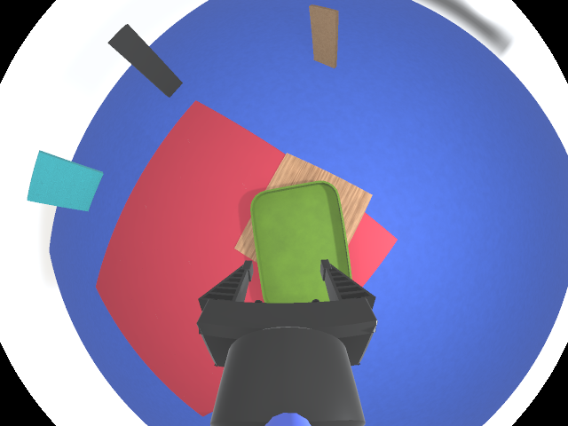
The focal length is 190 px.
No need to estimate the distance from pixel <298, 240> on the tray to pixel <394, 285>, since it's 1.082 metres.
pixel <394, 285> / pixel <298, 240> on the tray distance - 1.082 metres
